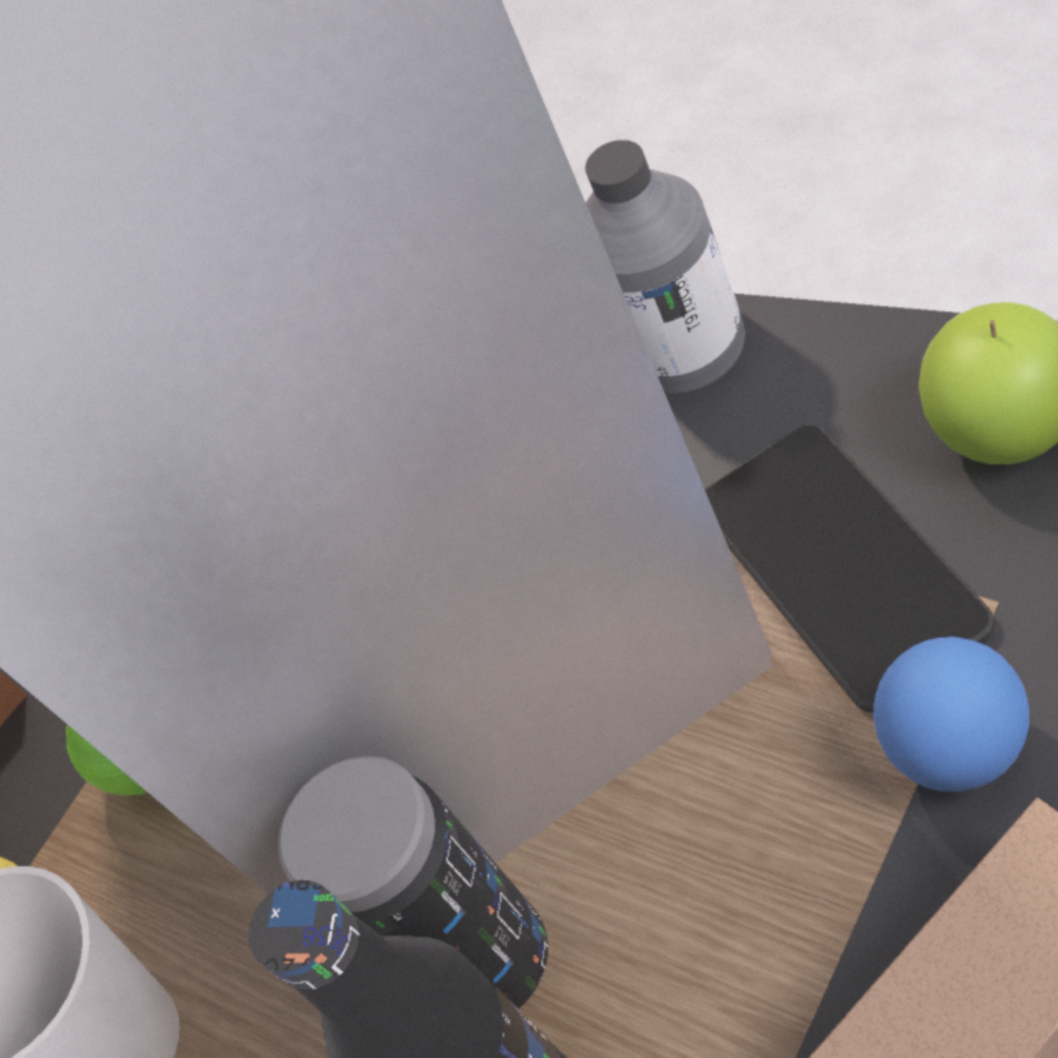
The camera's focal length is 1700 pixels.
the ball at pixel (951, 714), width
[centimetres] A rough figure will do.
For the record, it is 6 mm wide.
I think there's been a mix-up: it looks like 6 centimetres, not 6 mm.
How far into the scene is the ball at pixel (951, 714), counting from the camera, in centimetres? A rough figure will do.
71 centimetres
